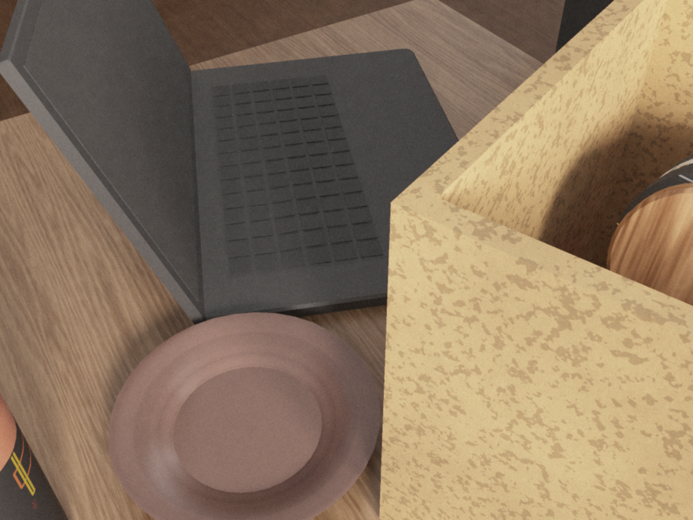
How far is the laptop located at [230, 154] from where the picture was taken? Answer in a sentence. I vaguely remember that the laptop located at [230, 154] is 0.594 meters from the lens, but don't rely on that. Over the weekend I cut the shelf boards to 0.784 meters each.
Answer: The laptop located at [230, 154] has a depth from the camera of 0.637 meters.
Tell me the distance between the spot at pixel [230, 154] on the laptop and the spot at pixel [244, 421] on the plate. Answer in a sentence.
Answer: A string stretched from the spot at pixel [230, 154] on the laptop to the spot at pixel [244, 421] on the plate would measure 0.266 meters.
